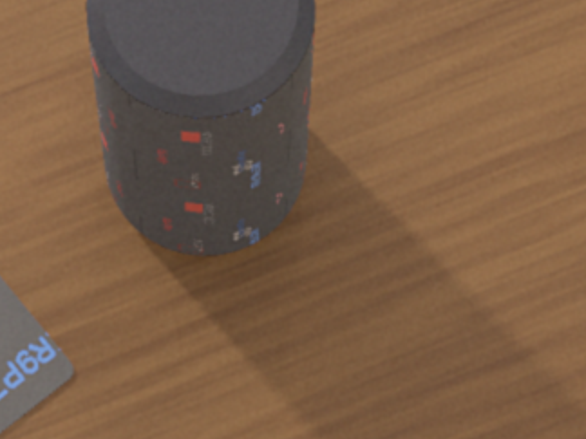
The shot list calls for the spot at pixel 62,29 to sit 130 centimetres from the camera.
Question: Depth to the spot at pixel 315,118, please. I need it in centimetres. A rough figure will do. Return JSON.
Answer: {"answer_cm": 100}

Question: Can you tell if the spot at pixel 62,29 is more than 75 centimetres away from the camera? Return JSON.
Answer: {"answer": true}

